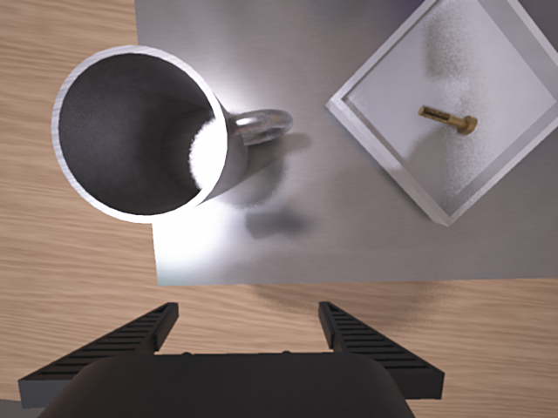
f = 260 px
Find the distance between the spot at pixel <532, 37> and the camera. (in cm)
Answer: 20.8
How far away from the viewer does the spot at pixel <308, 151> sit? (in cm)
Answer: 23.5
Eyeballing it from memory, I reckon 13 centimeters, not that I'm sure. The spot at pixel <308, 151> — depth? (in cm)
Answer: 23.5
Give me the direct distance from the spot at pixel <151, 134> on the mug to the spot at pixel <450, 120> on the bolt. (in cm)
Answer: 24.5
